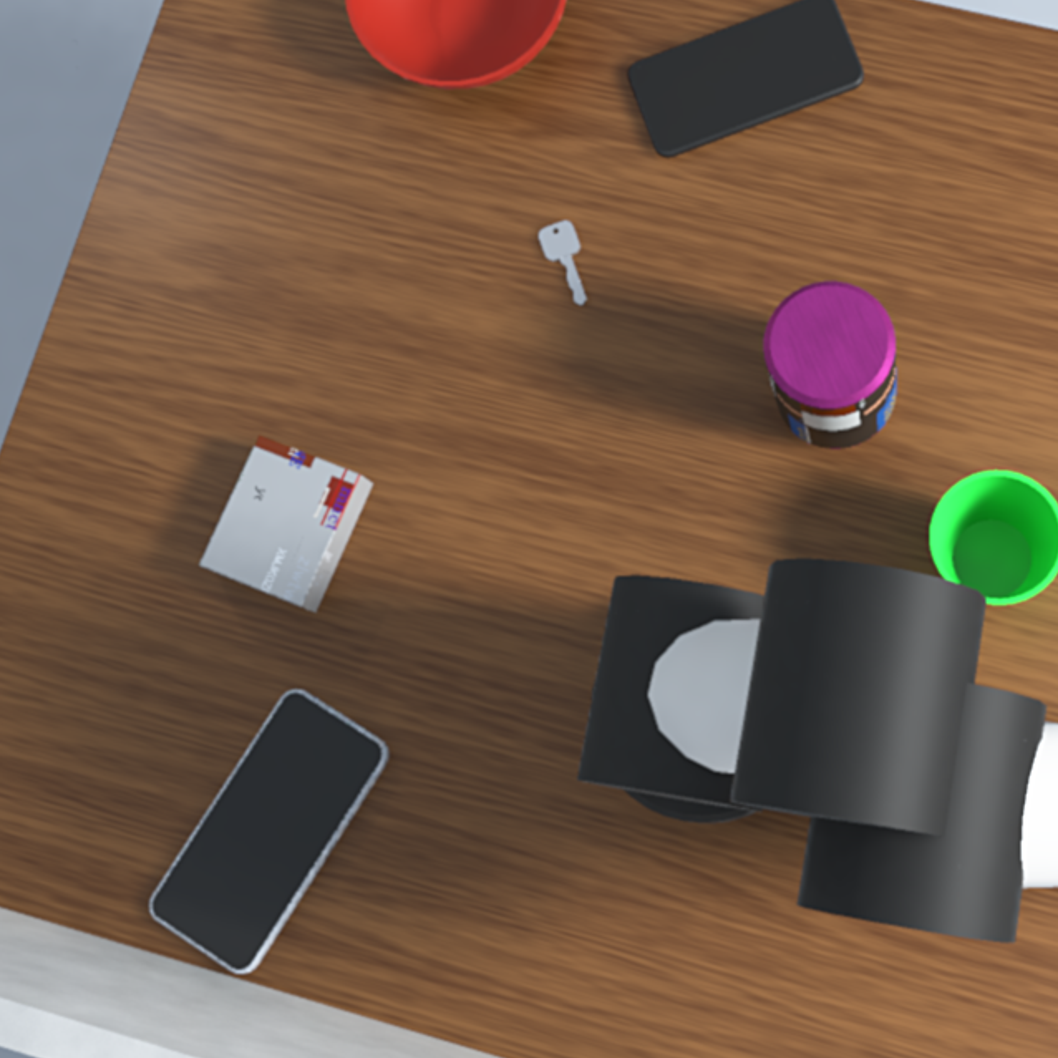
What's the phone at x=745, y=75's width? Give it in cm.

That'd be about 7 cm.

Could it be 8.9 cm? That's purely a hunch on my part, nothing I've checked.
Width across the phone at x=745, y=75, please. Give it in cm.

My estimate is 7 cm.

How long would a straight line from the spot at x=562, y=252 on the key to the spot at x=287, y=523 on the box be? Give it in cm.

Estimated: 23.9 cm.

